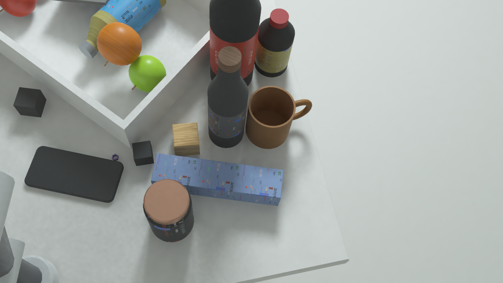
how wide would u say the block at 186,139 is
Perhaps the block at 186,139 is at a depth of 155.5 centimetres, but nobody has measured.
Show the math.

Distance ≈ 81.0 cm
Endpoints: (173, 140), (198, 138)
Apparent span = √((198 − 173)² + (140 − 138)²) = 25 px
Focal length ≈ 510 px
Physical span = distance × apparent span / focal length = 81.0 × 25 / 510 = 4.0 cm
